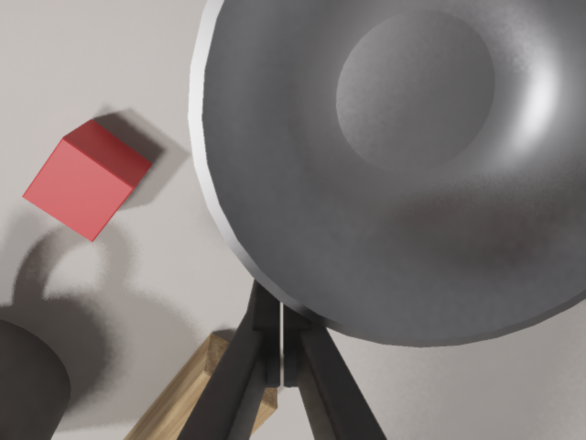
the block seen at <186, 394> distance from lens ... 17.3 centimetres
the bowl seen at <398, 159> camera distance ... 15.8 centimetres
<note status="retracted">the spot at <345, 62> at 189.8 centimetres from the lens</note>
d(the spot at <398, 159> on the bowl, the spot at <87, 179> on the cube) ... 9.8 centimetres
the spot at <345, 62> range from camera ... 14.4 centimetres
